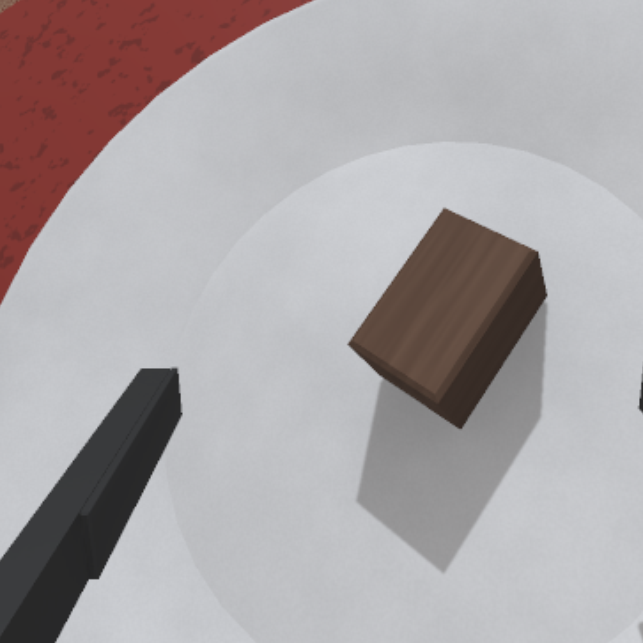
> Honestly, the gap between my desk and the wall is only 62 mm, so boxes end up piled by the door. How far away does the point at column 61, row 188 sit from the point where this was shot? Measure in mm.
257 mm
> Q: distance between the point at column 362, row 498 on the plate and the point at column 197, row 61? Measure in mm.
185 mm
